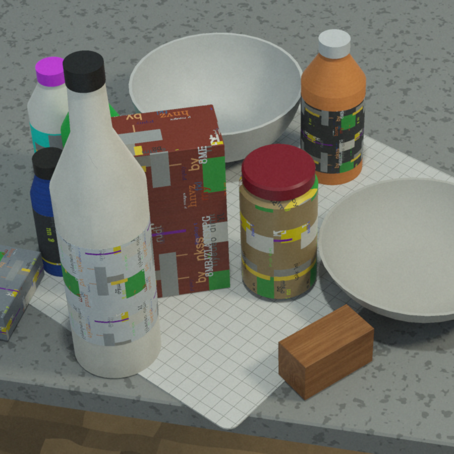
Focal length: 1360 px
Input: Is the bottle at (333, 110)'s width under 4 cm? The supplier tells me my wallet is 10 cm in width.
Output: No
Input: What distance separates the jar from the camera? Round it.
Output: Roughly 117 cm
